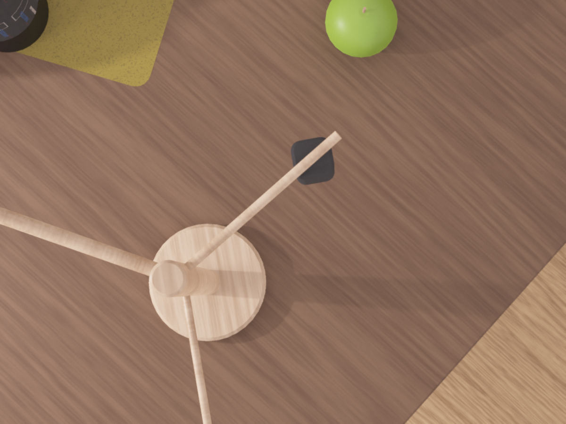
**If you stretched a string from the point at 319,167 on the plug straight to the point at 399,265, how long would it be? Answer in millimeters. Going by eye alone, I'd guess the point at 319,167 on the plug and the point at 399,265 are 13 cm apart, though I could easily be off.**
Measured point to point, the point at 319,167 on the plug and the point at 399,265 are 307 mm apart.

